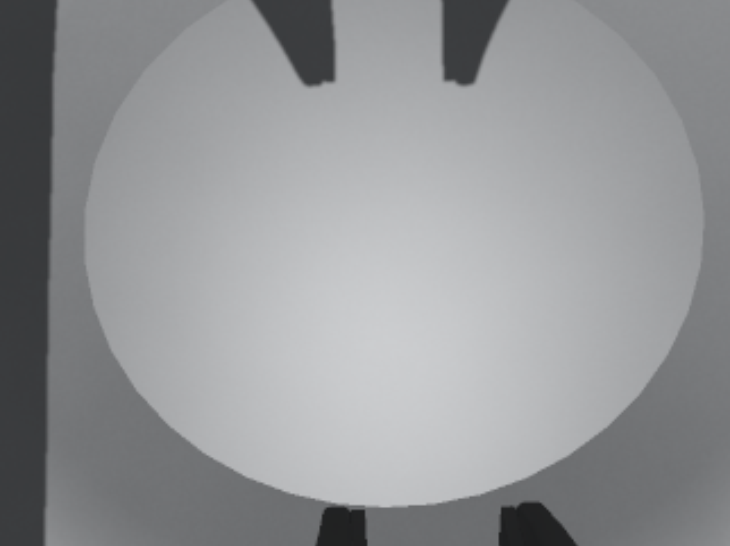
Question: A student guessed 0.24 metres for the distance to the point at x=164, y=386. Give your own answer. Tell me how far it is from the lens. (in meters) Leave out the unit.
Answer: 0.172

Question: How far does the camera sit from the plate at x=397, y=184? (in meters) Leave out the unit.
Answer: 0.158

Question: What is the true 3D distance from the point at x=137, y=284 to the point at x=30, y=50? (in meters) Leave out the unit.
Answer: 0.039

